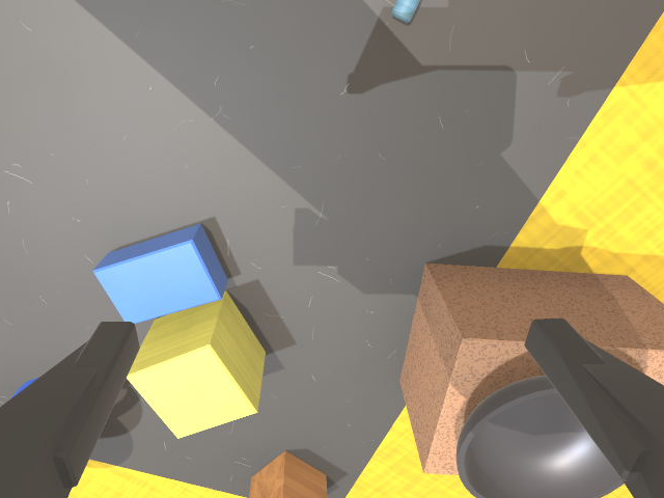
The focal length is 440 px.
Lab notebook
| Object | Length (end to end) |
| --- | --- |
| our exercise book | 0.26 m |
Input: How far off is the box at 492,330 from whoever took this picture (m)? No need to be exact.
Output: 0.22 m.
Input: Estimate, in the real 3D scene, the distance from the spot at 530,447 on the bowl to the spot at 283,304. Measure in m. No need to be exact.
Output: 0.16 m.
